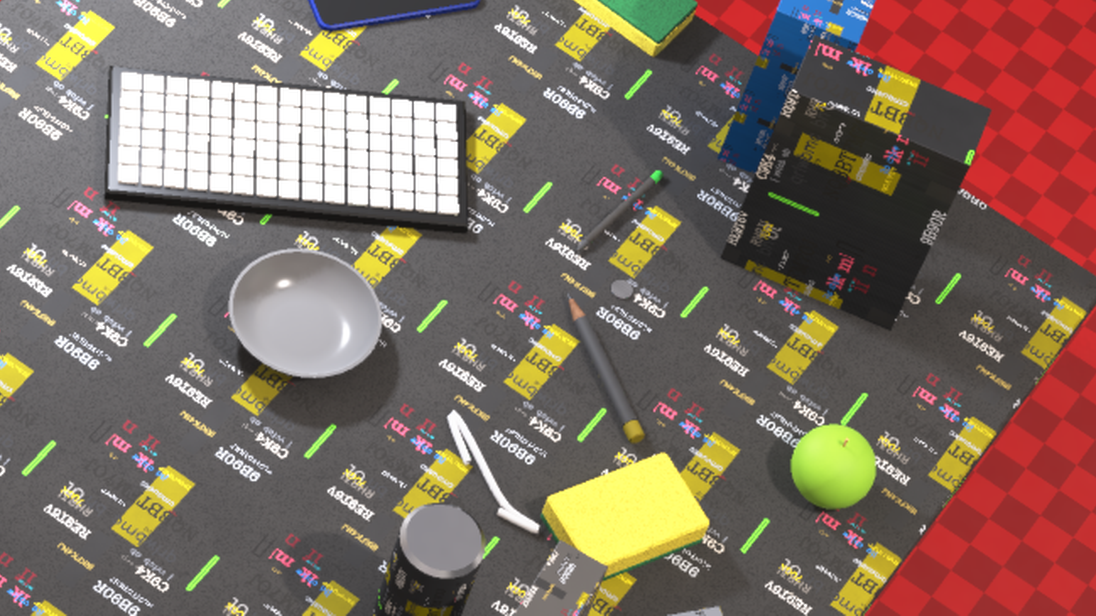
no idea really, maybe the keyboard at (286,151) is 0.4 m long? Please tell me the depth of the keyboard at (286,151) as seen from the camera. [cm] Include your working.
True size ≈ 30.1 cm
Edges: (106, 132), (466, 166)
Size in the image = √((466 - 106)² + (166 - 132)²) = 362 px
Focal length ≈ 4330 px
Depth = focal length · true size / size in the image = 4330 · 30.1 / 362 = 360.0 cm
